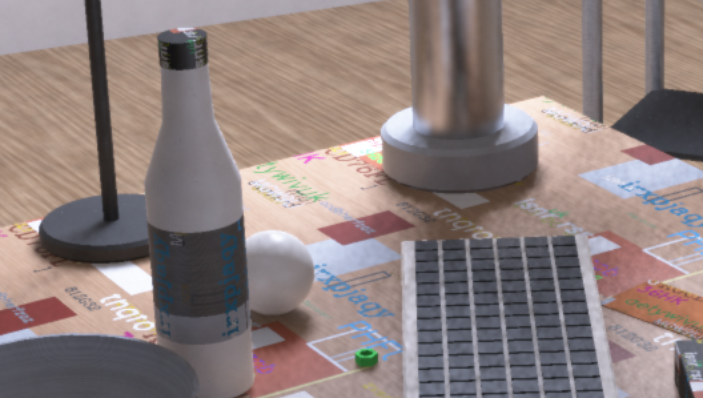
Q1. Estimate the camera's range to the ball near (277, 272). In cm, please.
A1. About 165 cm

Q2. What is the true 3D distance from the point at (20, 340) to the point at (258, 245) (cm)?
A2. About 19 cm

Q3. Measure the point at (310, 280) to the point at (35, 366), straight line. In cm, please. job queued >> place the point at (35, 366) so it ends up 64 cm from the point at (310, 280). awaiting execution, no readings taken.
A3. About 21 cm

